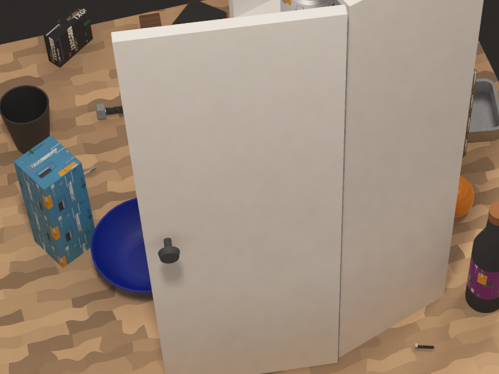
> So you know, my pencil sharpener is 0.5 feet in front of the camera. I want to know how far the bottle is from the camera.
7.1 feet
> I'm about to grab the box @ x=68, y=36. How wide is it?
0.3 feet
